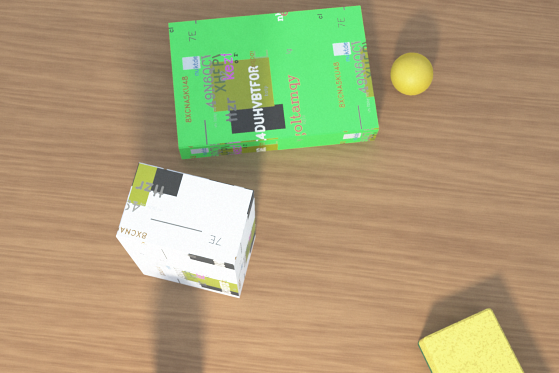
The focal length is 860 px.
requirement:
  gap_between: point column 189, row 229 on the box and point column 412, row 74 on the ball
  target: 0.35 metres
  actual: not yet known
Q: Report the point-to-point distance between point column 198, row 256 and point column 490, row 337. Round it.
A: In the real scene, point column 198, row 256 and point column 490, row 337 are separated by 0.29 metres, point to point.
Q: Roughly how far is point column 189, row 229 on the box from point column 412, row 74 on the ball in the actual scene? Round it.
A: The 3D distance between point column 189, row 229 on the box and point column 412, row 74 on the ball comes to 0.3 metres.
